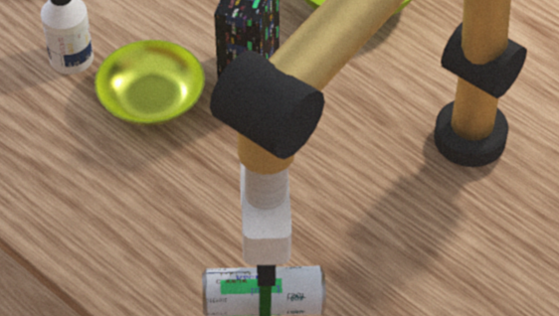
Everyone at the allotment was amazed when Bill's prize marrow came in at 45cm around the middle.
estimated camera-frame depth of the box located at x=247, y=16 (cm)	181
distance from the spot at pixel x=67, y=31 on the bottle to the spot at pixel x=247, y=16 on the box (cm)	26
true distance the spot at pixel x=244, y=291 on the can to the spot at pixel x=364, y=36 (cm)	34
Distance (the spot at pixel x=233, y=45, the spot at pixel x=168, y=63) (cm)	15
